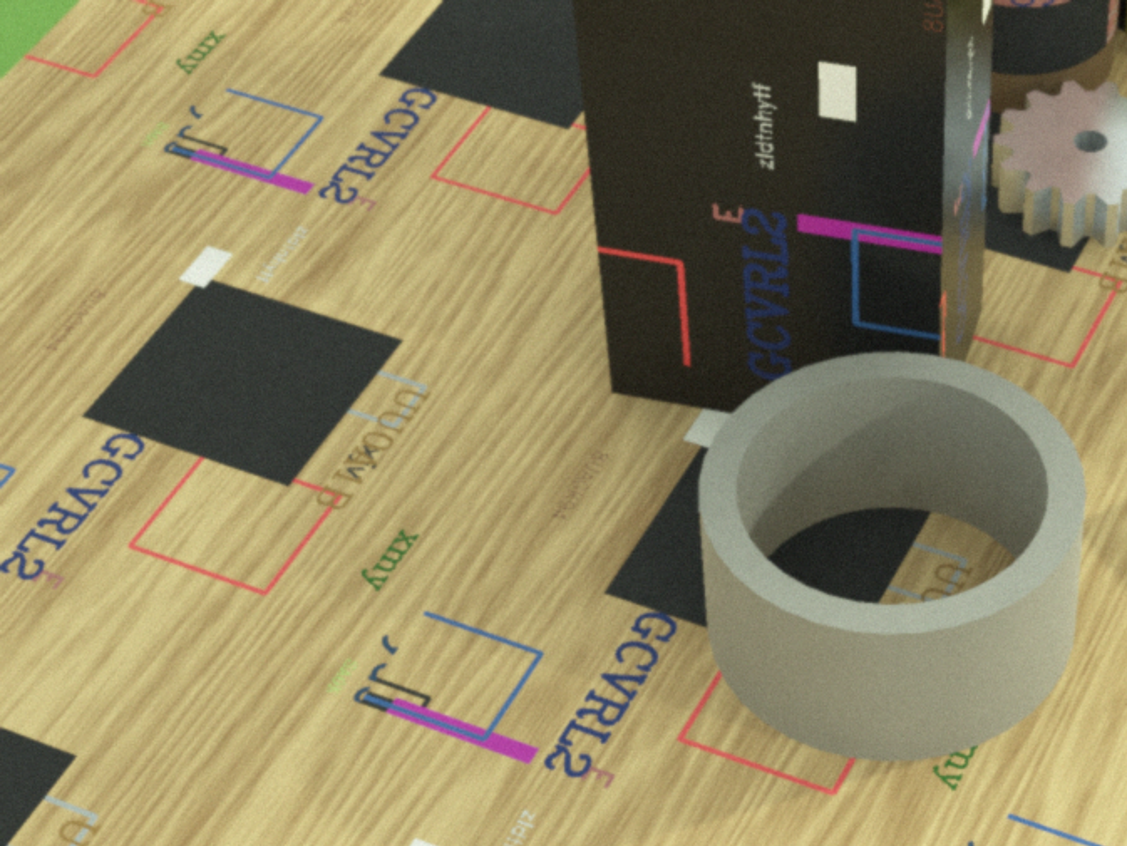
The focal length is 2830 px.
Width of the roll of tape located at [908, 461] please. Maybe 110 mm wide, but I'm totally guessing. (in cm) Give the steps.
Distance from the camera ≈ 67.8 cm
Edge pixels: (704, 556), (1080, 556)
Span in pixels = 1080 - 704 = 376 px
Physical span = distance from the camera · span in pixels / focal length = 67.8 · 376 / 2830 = 9.0 cm
